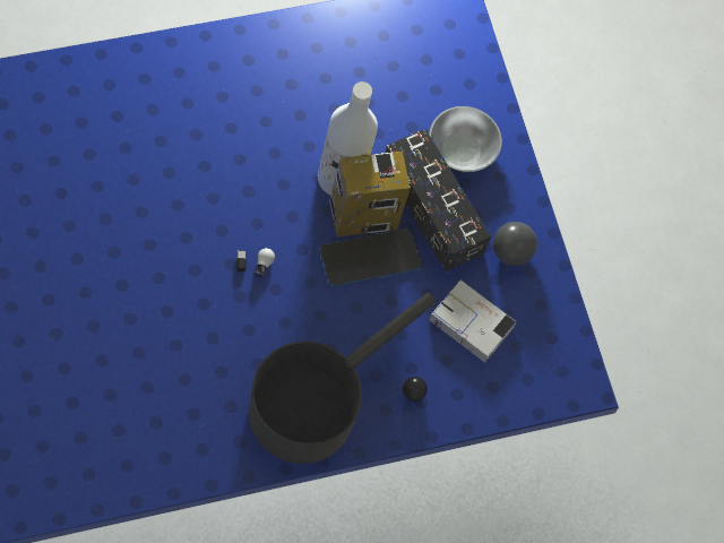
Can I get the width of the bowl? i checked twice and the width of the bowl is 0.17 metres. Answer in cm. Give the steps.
Real span = 17.0 cm, as given
So the width is 17.0 cm.
